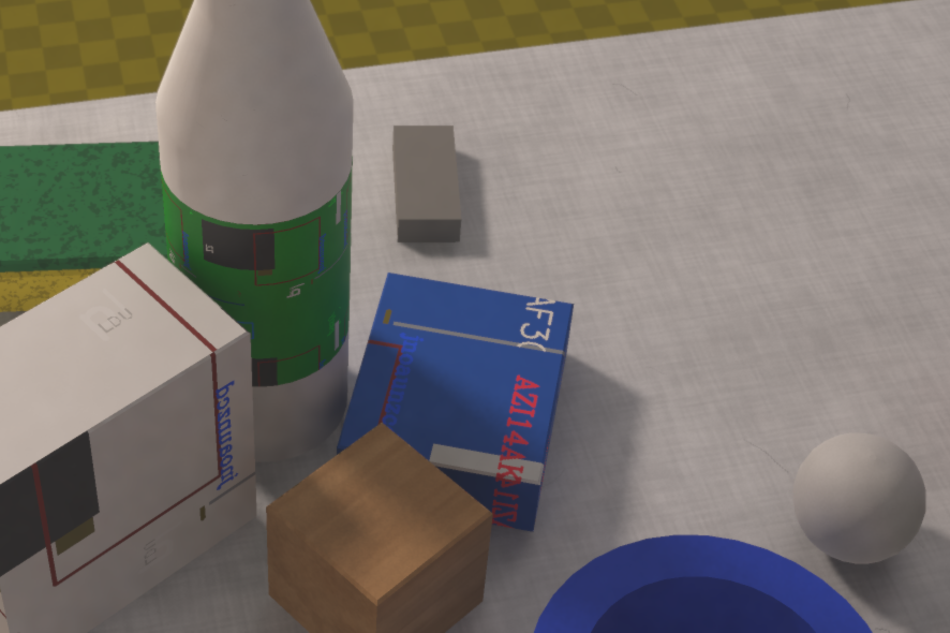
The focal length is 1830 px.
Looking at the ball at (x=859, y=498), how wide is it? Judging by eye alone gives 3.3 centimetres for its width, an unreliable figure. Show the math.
Depth ≈ 59.3 cm
Edges: (792, 498), (925, 498)
Span in pixels = 925 - 792 = 133 px
True span = depth × span in pixels / focal length = 59.3 × 133 / 1830 = 4.3 cm
